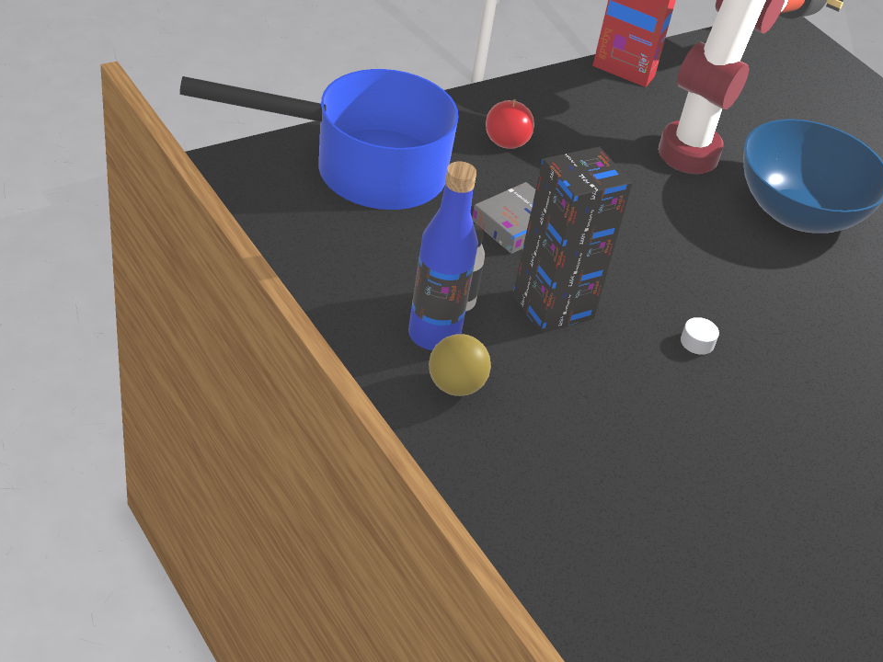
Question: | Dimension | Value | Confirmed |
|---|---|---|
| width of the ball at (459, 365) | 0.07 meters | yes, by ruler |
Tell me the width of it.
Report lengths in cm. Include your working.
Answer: Real size ≈ 7.0 cm, as given
There's nothing to calculate: the width is 7.0 cm.
